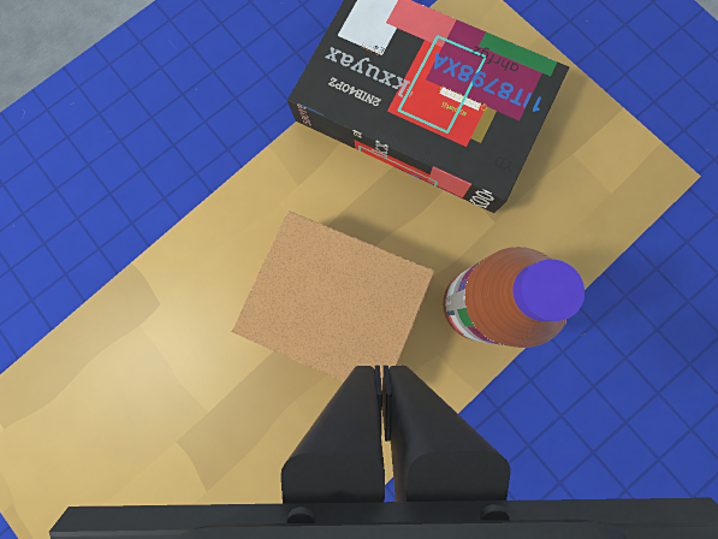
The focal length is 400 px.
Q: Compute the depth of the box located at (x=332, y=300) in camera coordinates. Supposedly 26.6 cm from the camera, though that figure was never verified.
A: Around 29 cm
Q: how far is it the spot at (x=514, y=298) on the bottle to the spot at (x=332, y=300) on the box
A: Around 12.9 cm
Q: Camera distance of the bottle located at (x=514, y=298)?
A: Around 21 cm
